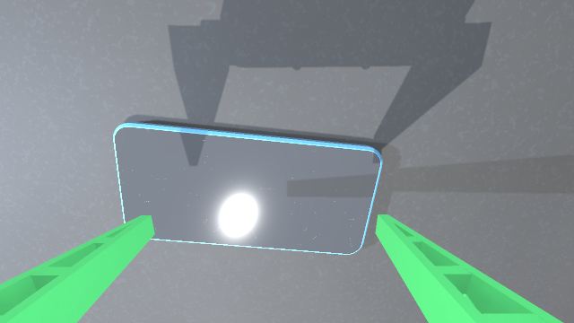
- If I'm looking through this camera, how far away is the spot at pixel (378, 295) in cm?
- 16 centimetres.
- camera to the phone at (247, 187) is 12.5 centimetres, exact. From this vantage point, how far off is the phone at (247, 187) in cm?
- 12.5 centimetres.
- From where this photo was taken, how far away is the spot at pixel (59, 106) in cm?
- 11.8 centimetres.
